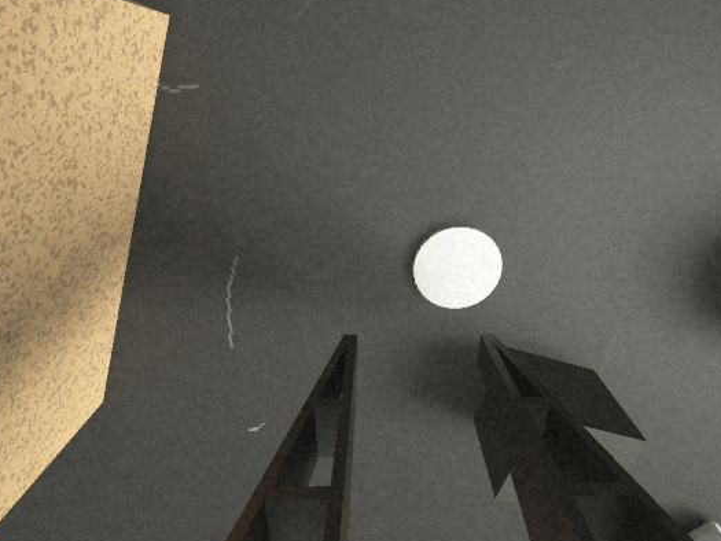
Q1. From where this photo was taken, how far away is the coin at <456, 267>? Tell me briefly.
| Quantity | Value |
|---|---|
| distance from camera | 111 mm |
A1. You said it's 111 mm.

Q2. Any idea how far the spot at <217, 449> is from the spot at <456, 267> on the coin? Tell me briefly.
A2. It comes to 96 mm.

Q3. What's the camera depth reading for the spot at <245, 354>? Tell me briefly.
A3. Depth: 127 mm.

